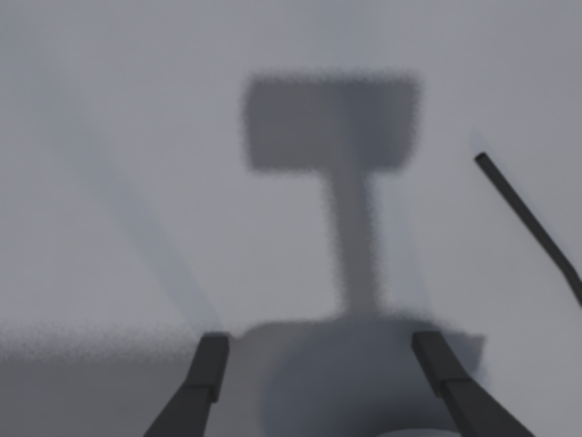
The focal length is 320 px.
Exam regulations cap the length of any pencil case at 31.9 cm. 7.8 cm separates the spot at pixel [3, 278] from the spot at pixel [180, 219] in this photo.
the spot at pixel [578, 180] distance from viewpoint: 11.9 cm
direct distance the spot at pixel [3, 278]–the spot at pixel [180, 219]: 7.8 cm
